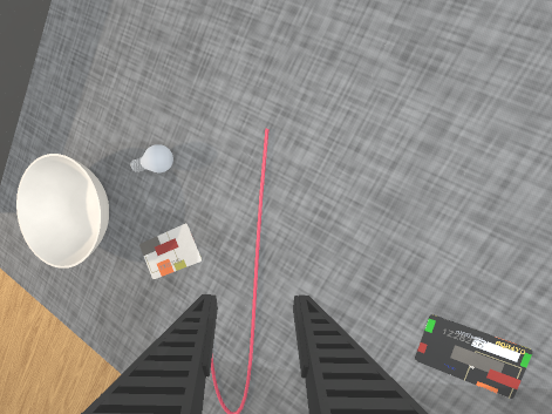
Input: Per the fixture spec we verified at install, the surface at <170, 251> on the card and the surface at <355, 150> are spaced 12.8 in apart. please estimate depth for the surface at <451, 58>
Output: That's 12.8 in.
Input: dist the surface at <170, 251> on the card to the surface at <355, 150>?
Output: It comes to 12.8 in.
